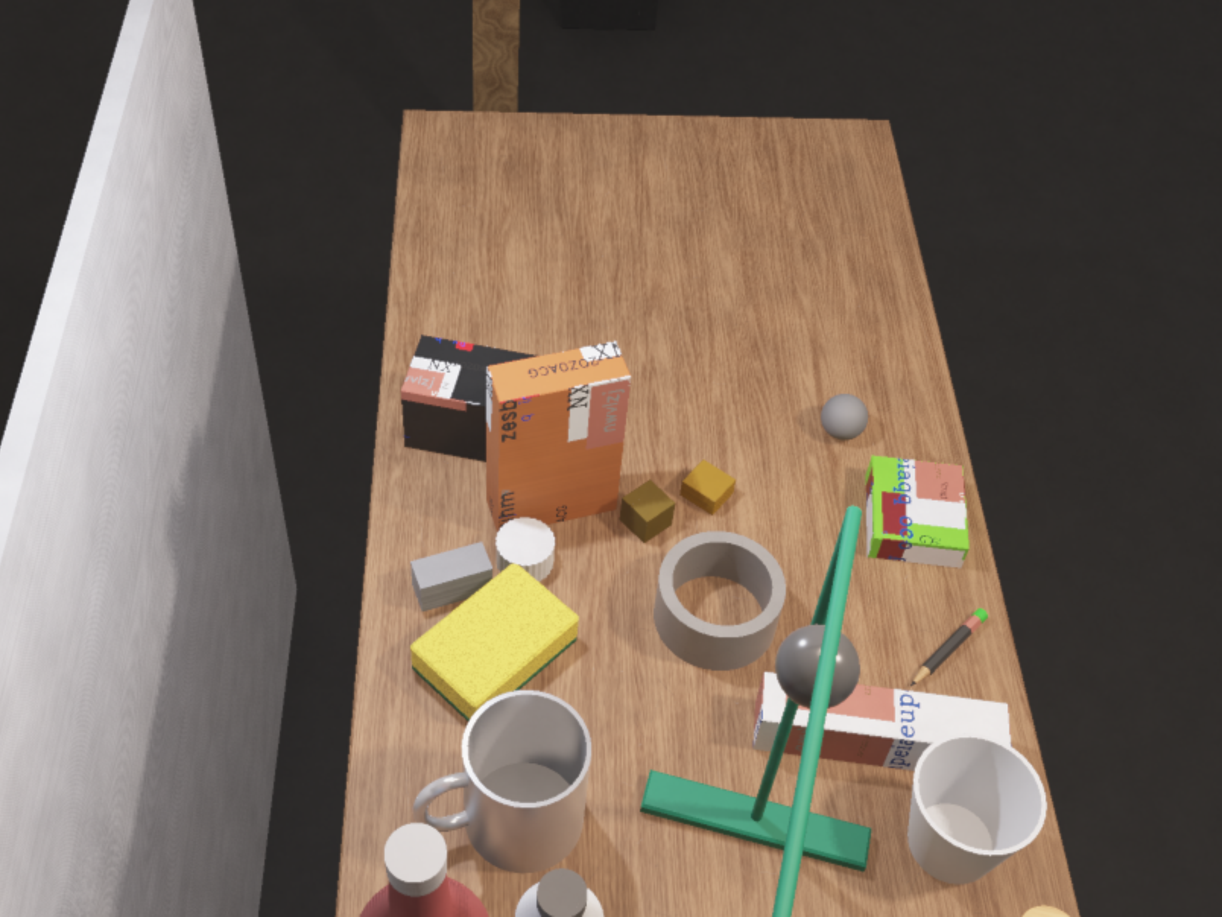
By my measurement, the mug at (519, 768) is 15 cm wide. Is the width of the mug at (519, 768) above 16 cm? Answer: No.
